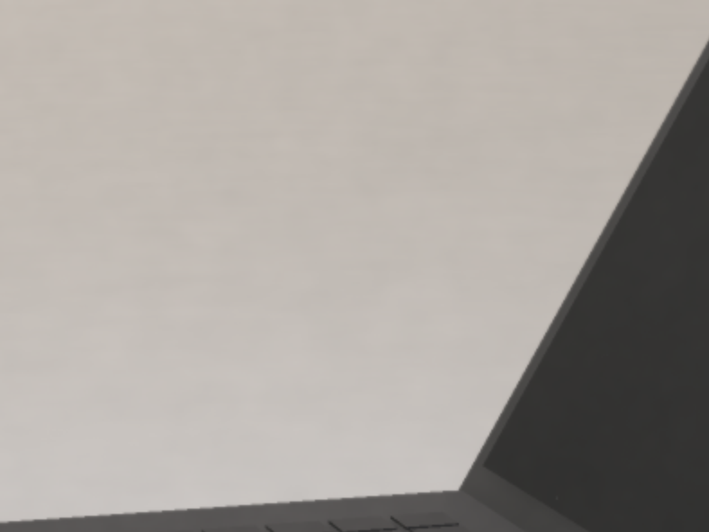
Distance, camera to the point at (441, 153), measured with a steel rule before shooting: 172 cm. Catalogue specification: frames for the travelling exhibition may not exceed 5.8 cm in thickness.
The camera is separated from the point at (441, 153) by 172 cm.
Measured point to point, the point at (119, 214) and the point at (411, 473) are 61 cm apart.
